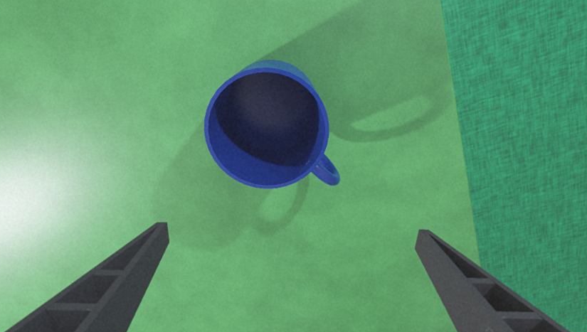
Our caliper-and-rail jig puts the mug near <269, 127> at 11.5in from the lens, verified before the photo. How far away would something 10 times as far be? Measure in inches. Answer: It works out to 115in.
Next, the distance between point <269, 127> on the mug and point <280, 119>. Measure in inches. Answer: 0.5in
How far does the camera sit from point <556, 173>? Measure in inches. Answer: Depth: 39.6in.
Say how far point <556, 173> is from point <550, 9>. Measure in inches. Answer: It comes to 19in.
